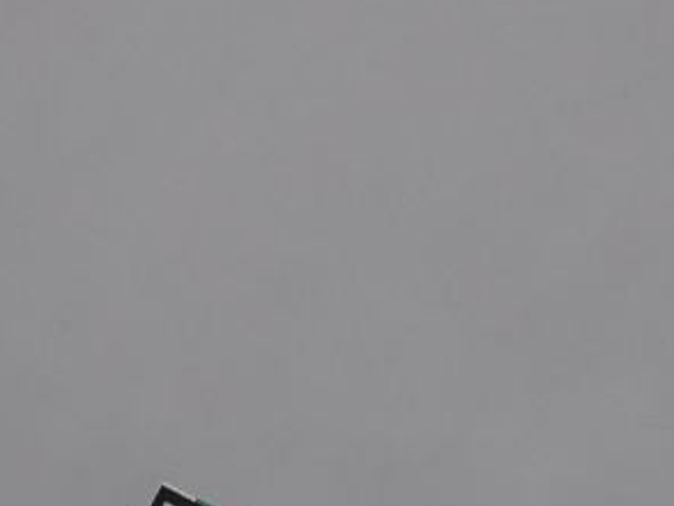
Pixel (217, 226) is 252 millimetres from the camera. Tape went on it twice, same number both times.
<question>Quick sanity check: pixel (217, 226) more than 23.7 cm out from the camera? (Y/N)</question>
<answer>Y</answer>
